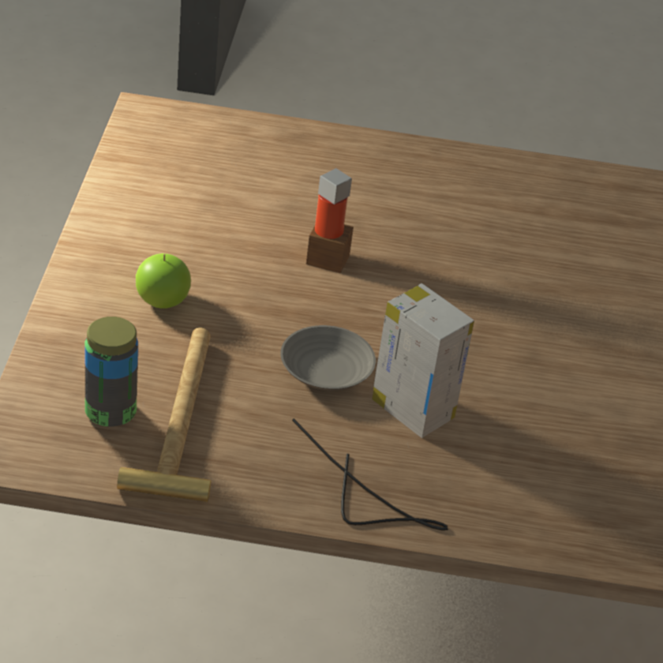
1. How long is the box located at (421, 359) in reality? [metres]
0.18 metres
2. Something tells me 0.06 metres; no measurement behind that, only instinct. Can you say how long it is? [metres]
0.18 metres
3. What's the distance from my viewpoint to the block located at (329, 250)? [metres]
2.26 metres
